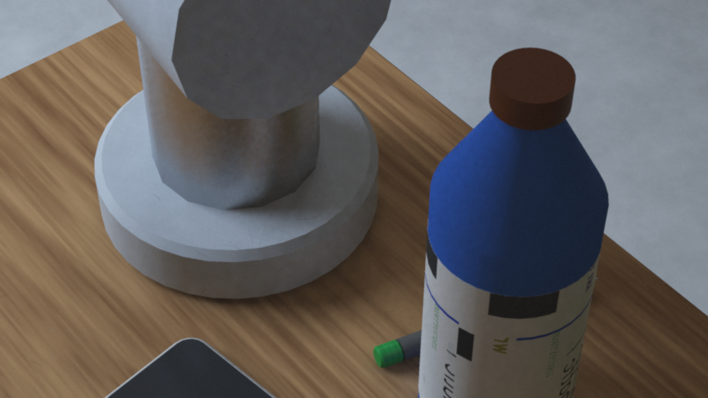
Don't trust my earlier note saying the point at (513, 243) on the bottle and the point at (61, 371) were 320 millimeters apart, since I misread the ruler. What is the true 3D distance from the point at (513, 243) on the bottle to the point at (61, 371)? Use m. About 0.25 metres
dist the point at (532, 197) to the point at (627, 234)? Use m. About 1.066 metres
